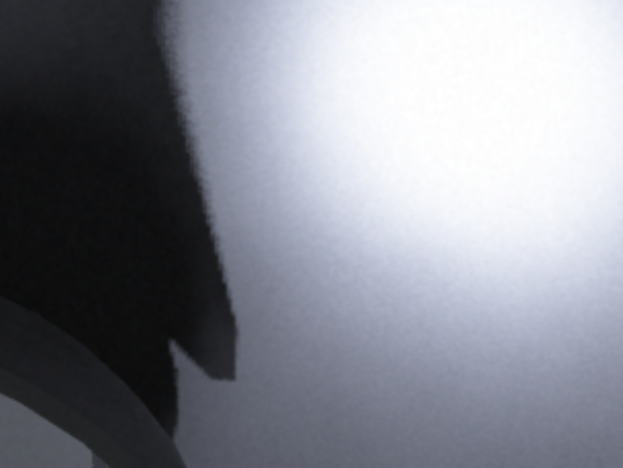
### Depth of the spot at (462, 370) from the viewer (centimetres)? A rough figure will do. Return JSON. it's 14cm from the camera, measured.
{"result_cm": 14}

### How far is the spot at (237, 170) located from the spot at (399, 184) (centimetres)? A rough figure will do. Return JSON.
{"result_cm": 2}

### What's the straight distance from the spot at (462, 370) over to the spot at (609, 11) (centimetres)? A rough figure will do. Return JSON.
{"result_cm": 6}

